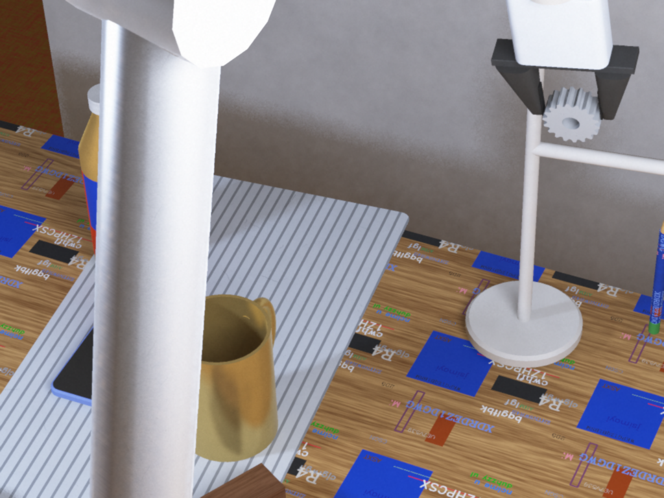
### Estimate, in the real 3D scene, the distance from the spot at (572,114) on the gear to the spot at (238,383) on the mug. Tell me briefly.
Somewhere around 37 cm.

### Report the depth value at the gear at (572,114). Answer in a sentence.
The camera is 124.5 cm from the gear at (572,114).

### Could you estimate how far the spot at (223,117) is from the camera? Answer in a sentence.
It's 218.2 cm away.

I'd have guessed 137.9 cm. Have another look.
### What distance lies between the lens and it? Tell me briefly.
Maybe 218.2 cm.

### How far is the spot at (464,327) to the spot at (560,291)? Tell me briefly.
Straight line: 9.2 cm.

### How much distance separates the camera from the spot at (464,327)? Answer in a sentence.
It's about 161.7 cm away.

